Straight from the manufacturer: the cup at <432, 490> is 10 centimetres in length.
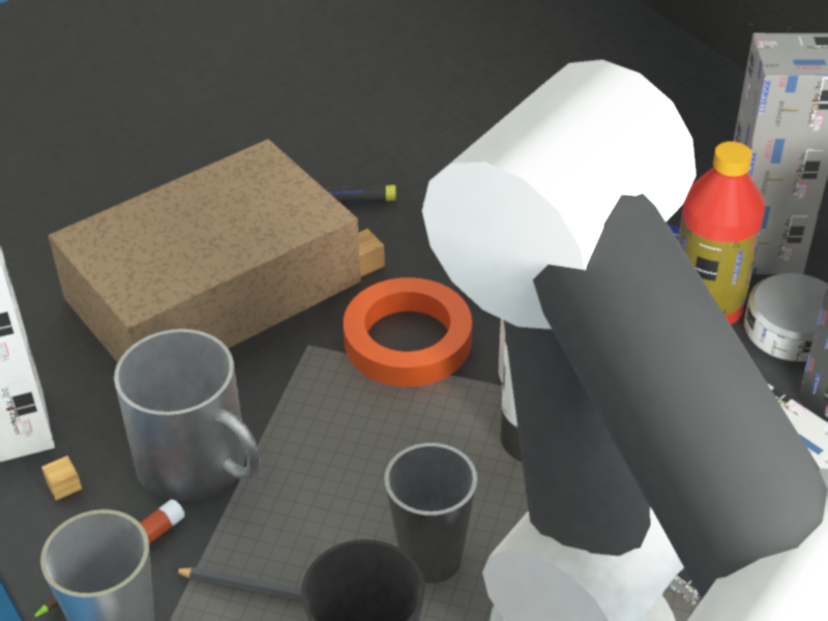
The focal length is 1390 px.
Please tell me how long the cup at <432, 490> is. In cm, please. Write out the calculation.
Actual size = 10.0 cm (given)
There's nothing to calculate: the length is 10.0 cm.
